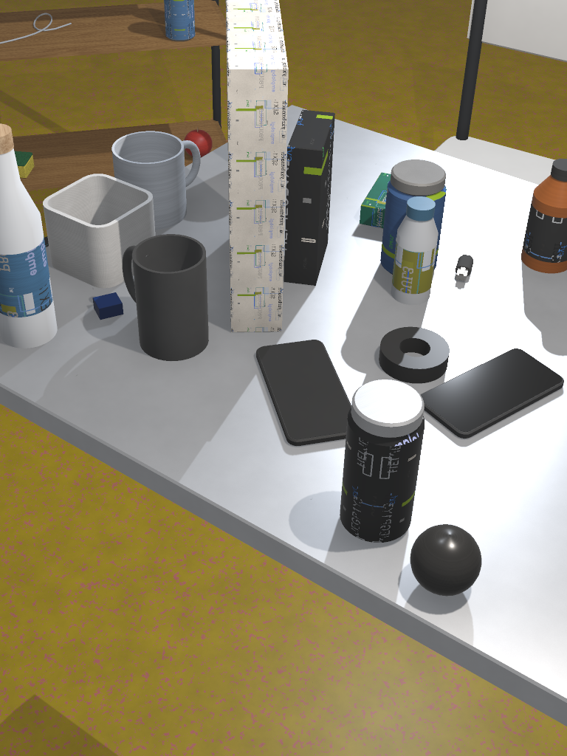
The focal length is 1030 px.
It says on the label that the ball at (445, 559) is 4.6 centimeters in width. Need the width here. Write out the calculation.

Actual size = 4.6 cm (as stated)
No estimate is needed, so the answer is 4.6 cm.
